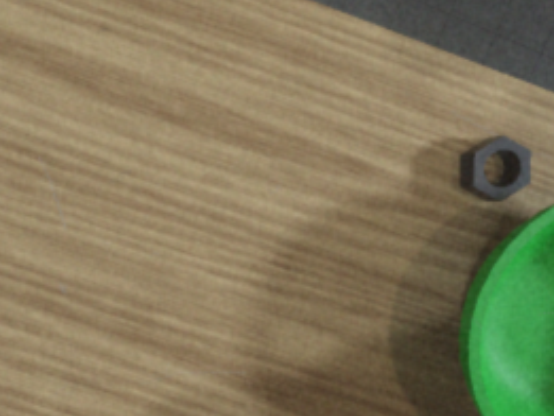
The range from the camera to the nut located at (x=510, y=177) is 0.218 metres.
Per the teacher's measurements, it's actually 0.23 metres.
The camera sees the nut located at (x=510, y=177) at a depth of 0.23 metres.
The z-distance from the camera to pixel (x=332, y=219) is 0.222 metres.
